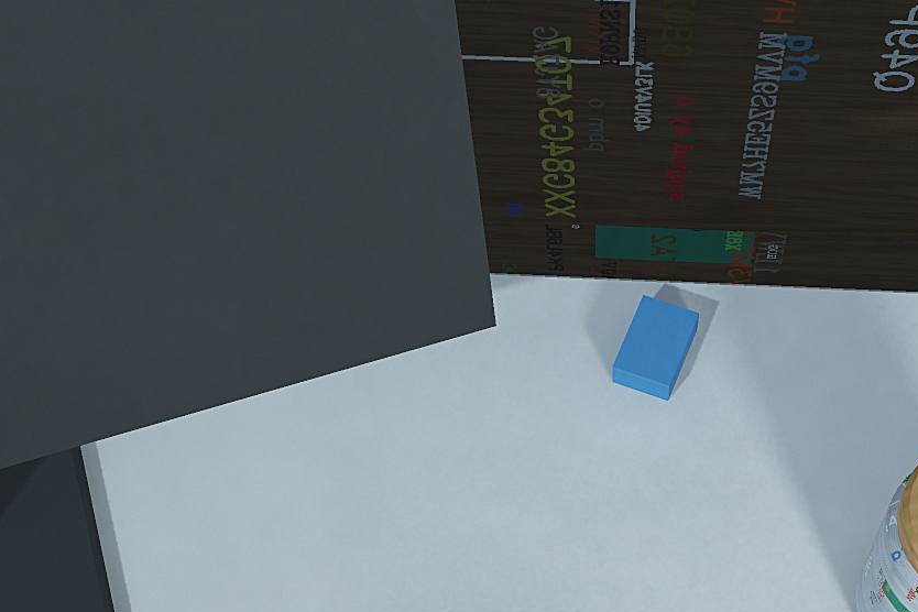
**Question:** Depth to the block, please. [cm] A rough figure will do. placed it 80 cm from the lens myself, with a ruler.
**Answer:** 80 cm

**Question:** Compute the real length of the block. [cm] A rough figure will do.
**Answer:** roughly 5 cm

